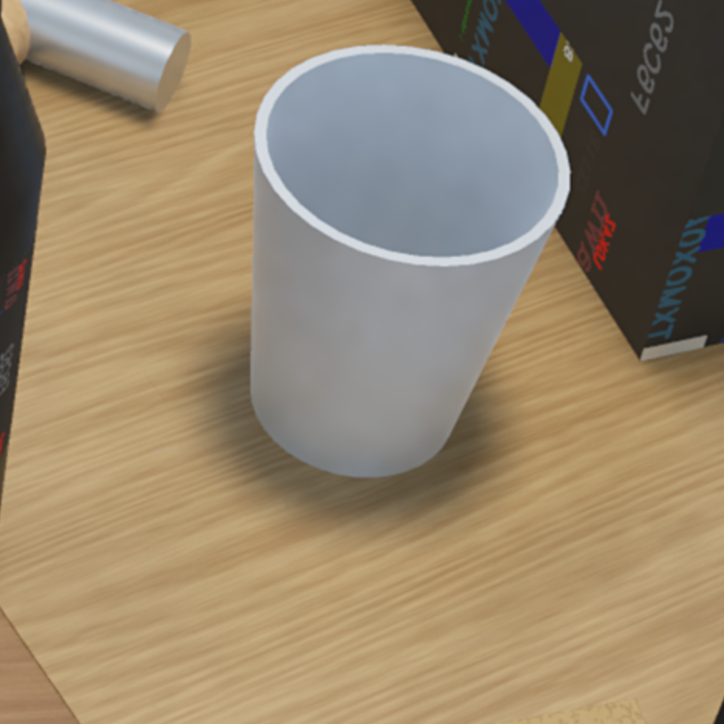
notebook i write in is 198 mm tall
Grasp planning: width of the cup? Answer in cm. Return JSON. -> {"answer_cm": 7.7}
